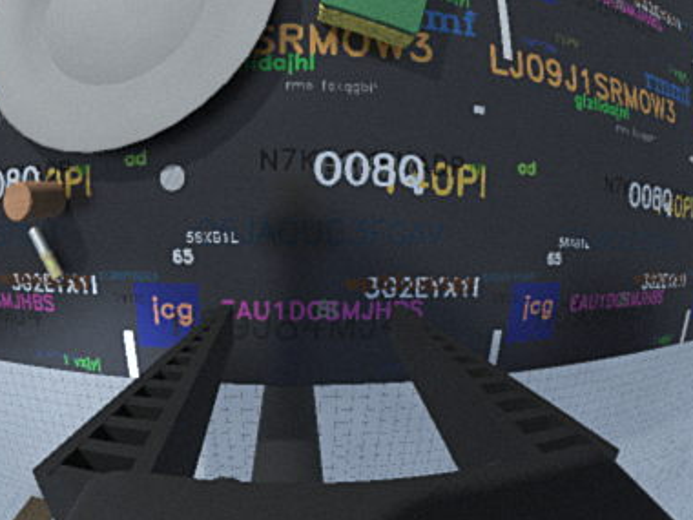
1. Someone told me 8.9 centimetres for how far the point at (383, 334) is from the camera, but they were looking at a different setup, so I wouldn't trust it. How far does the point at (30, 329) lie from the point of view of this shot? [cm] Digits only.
24.6
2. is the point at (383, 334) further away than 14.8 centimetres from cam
Yep.
